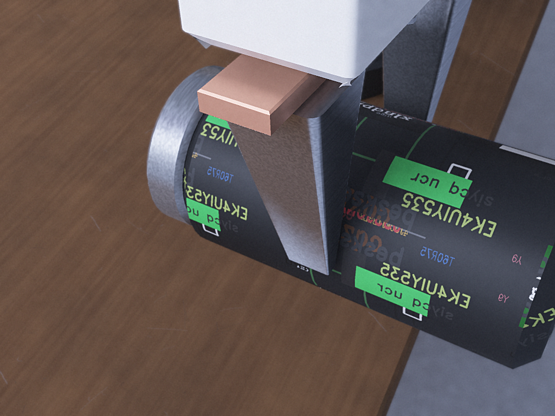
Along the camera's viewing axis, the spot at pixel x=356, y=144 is 0.217 meters out.
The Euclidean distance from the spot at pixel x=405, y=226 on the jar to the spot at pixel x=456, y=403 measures 1.053 meters.
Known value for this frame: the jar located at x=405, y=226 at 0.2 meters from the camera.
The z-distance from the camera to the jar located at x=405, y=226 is 0.2 meters.
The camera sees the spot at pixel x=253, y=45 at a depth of 0.148 meters.
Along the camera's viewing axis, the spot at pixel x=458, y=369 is 1.196 meters out.
